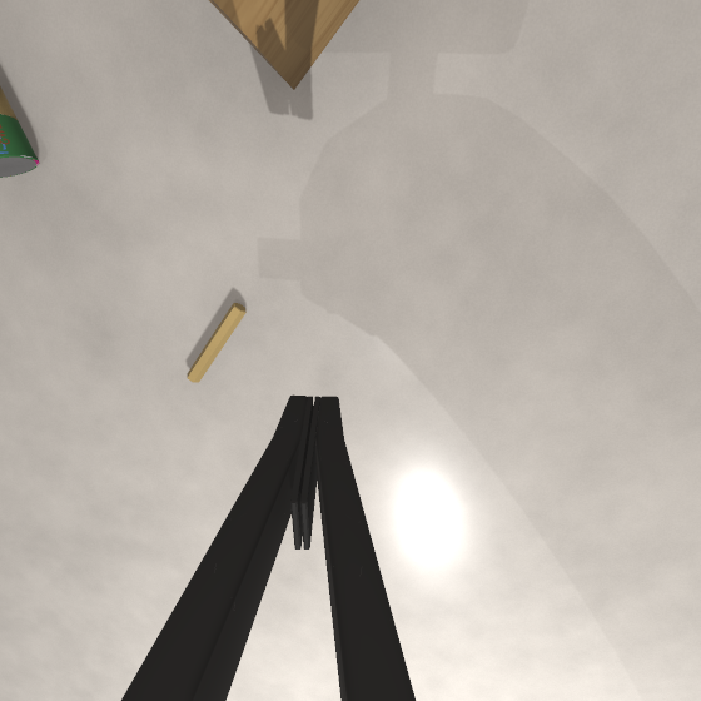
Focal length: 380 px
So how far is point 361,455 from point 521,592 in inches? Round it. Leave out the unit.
5
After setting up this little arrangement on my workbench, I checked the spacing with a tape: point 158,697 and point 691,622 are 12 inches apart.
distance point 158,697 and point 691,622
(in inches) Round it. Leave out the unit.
12
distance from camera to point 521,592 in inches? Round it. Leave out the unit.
9
